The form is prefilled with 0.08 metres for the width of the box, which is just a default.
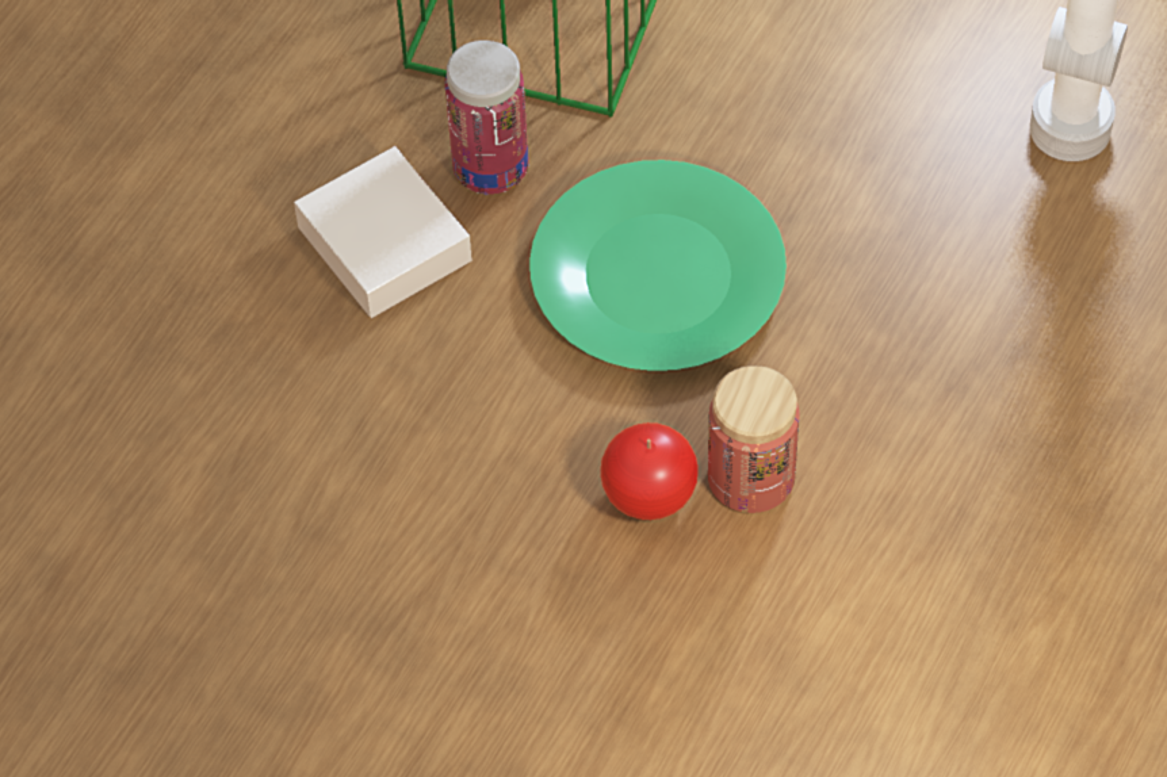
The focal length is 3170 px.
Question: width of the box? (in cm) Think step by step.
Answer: Depth: about 257.5 cm
Edges: (328, 262), (437, 200)
Size in the image = sqrt((437 - 328)^2 + (262 - 200)^2) = 125 px
Real size = depth * size in the image / focal length = 257.5 * 125 / 3170 = 10.2 cm
